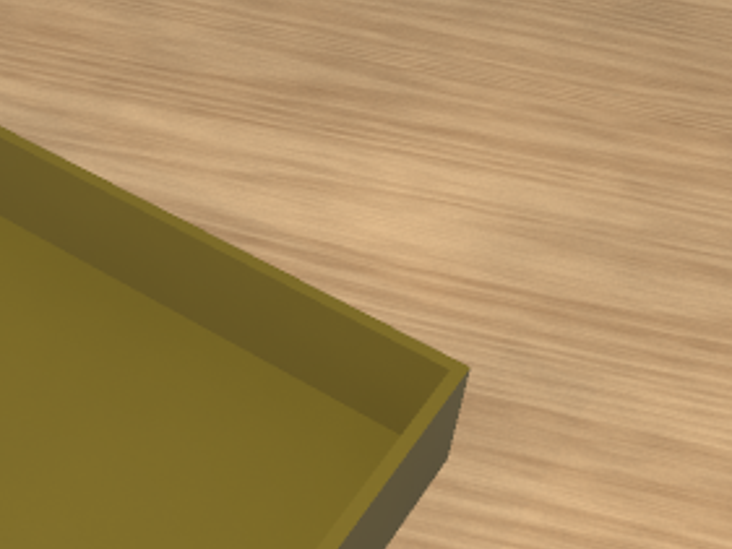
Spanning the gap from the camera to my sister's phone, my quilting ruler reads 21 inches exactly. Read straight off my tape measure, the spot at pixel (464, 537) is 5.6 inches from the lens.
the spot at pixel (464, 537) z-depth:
5.6 inches
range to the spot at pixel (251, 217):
7.1 inches
